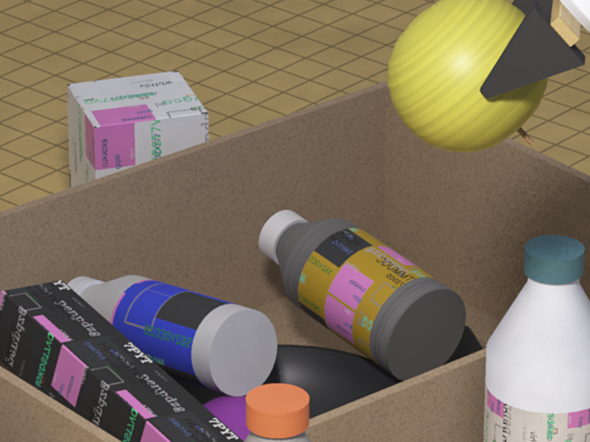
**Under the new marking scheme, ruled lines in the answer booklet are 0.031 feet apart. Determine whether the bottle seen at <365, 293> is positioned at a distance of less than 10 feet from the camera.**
yes

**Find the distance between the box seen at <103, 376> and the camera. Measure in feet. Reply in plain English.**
Looks like 6.3 feet.

